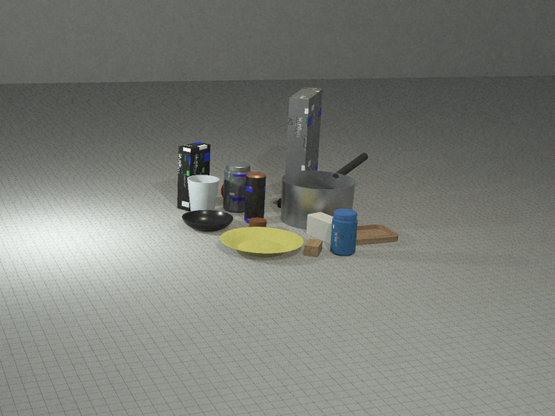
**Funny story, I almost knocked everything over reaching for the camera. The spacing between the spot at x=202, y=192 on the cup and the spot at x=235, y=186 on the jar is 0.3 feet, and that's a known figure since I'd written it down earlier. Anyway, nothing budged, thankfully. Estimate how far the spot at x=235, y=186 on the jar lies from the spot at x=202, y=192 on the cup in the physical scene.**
0.3 feet

